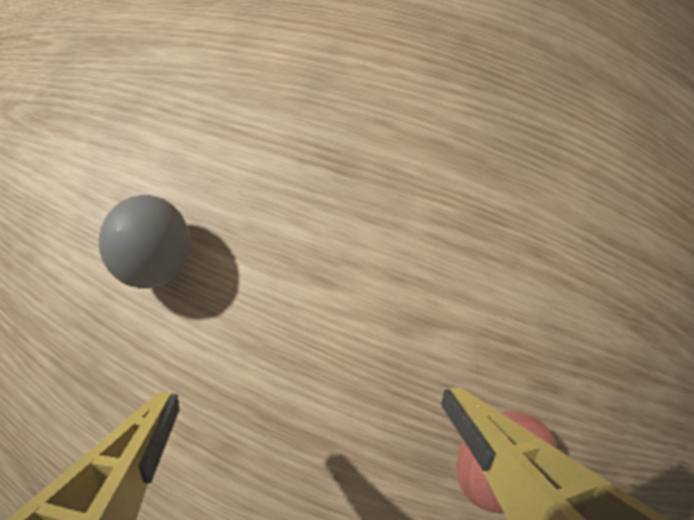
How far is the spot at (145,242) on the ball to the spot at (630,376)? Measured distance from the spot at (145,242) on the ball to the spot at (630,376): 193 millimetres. 193 millimetres
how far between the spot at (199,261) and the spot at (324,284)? 49 millimetres
